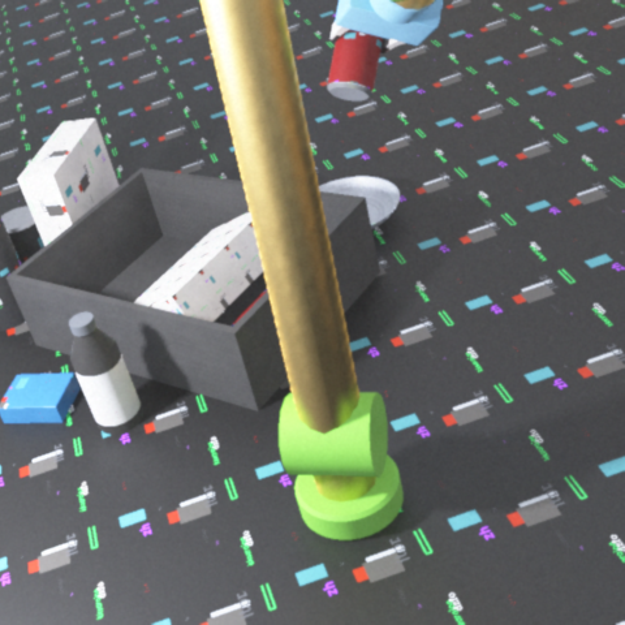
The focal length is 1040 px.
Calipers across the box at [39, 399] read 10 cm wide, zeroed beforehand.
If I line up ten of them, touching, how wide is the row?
100 cm
